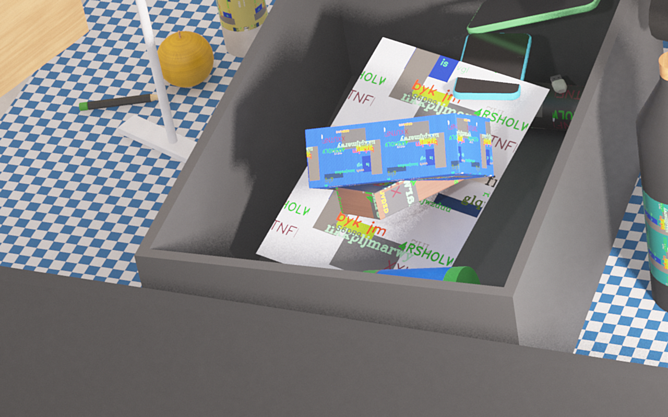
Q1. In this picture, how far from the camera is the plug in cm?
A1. around 316 centimetres

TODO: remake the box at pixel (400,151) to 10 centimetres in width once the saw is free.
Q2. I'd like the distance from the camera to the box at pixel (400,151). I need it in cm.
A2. around 281 centimetres

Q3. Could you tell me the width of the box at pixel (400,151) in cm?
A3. around 6 centimetres

